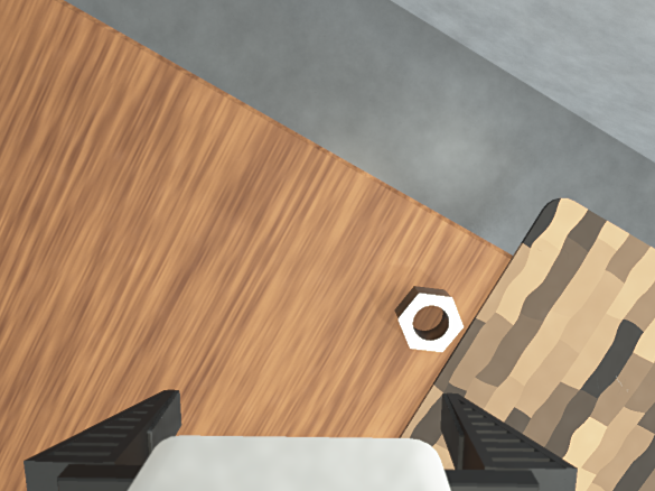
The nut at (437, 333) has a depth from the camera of 22.6 cm.
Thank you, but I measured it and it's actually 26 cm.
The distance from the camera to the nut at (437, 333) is 26 cm.
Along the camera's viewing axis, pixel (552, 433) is 27.7 cm out.
